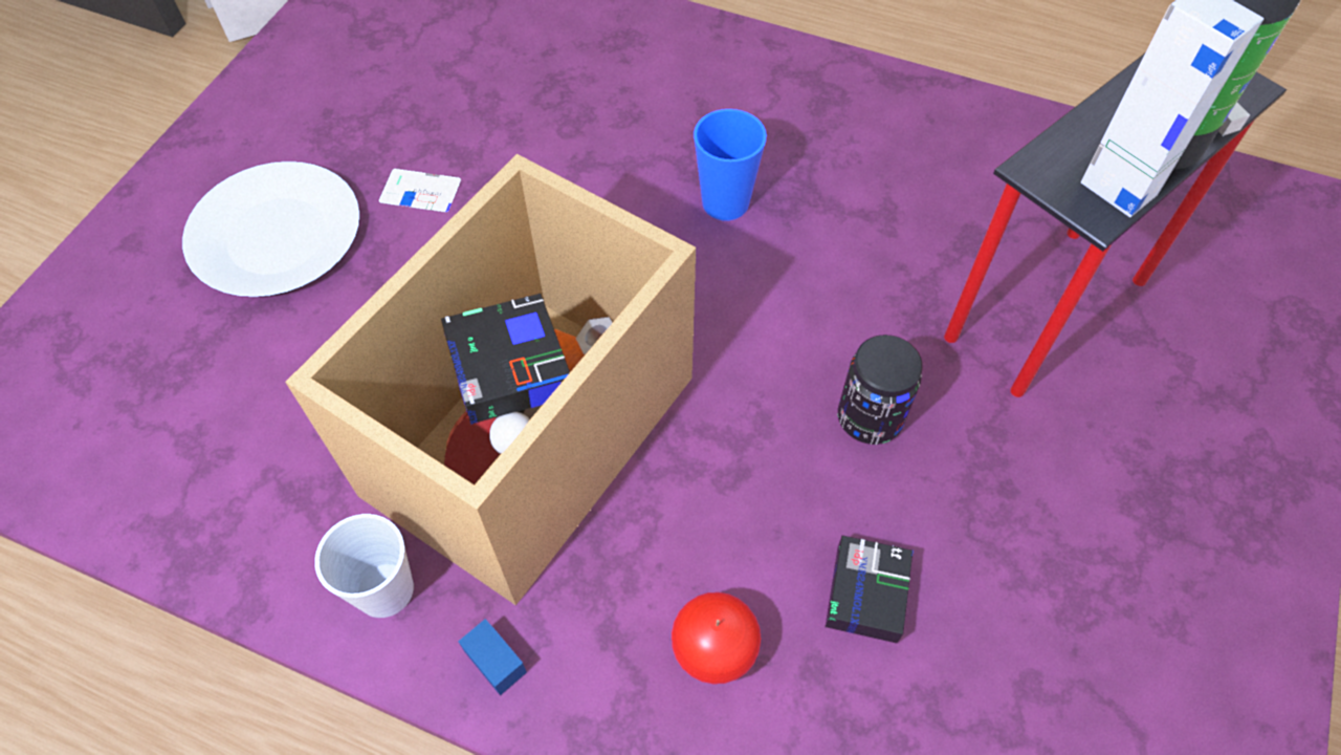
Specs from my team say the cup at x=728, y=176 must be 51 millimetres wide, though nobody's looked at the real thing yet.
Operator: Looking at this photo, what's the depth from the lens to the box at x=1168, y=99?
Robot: Its depth is about 741 millimetres.
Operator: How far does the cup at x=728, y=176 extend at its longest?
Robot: Around 120 millimetres long.
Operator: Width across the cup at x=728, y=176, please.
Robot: Something like 69 millimetres.
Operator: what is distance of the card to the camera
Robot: Approximately 1211 millimetres.
